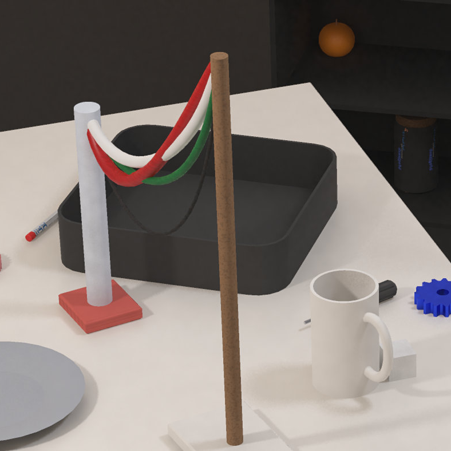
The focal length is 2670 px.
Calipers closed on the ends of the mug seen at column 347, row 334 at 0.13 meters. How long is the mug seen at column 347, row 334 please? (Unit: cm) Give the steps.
Actual size = 13.0 cm (as stated)
No estimate is needed, so the answer is 13.0 cm.
